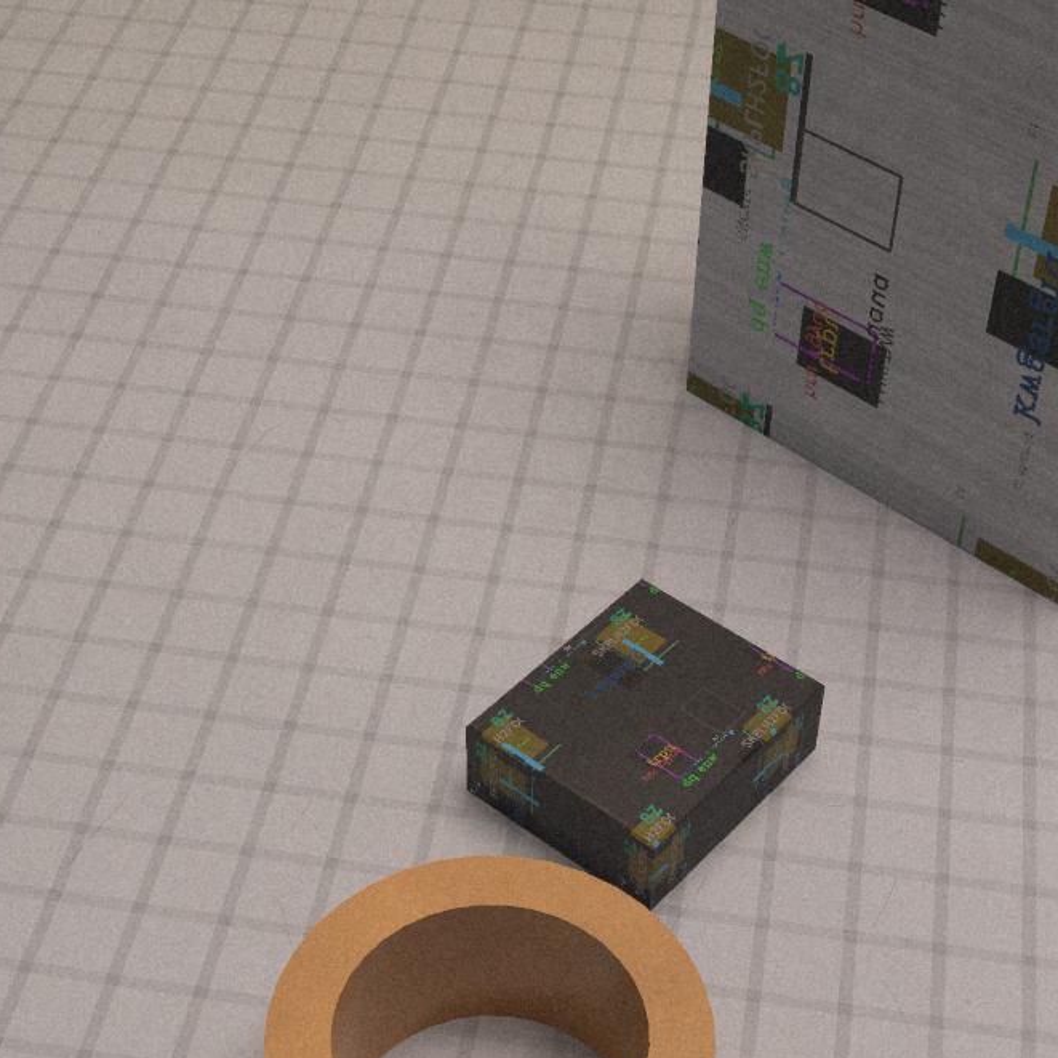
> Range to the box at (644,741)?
0.611 m
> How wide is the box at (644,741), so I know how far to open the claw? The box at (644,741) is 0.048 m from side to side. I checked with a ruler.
0.048 m
